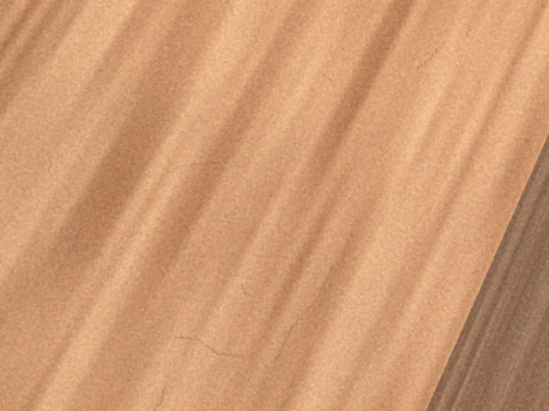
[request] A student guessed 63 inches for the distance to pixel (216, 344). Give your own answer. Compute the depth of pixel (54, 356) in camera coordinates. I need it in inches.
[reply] 11.1 inches
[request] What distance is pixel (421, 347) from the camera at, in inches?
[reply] 11.1 inches
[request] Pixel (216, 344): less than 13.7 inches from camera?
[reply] Yes
